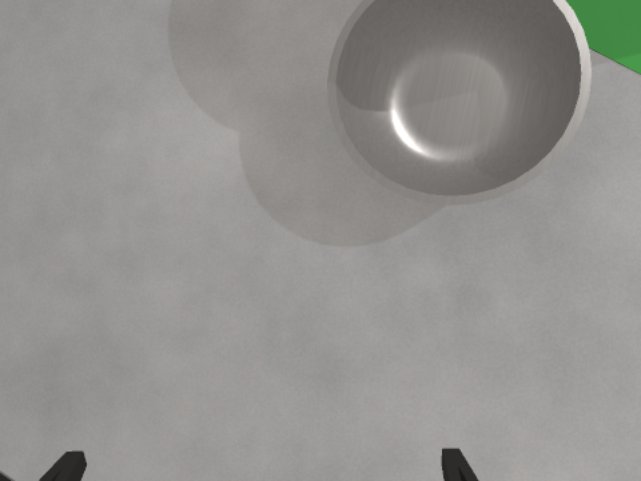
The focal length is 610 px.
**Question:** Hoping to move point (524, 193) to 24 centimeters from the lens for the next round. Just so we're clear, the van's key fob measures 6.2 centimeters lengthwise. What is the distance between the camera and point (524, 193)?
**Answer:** 20.8 centimeters

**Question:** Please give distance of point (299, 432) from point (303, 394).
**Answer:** 1.3 centimeters

